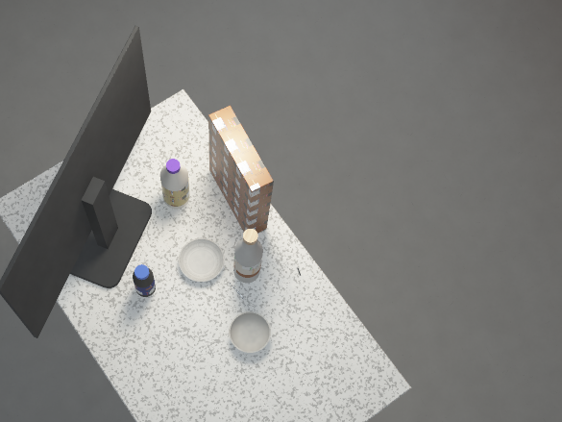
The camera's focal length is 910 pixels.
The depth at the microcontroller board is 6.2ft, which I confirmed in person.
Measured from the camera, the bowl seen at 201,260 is 7ft away.
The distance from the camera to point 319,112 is 10ft.
